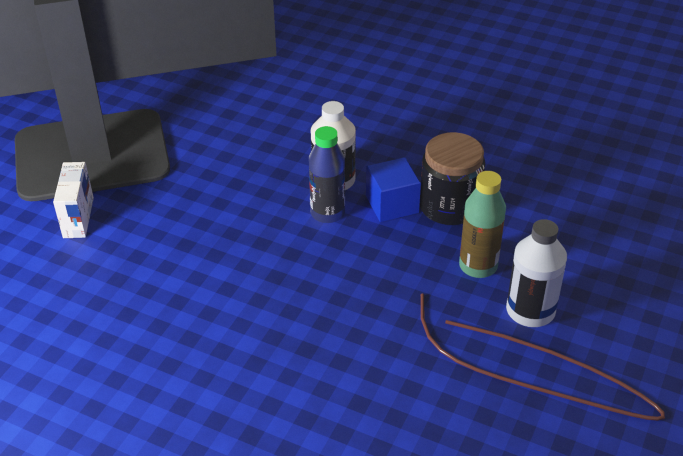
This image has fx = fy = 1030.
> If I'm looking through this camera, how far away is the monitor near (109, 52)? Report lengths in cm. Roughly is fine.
Approx. 143 cm
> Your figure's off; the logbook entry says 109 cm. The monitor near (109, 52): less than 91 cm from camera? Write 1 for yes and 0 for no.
0
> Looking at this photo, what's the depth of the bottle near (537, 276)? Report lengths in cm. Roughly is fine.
Approx. 94 cm
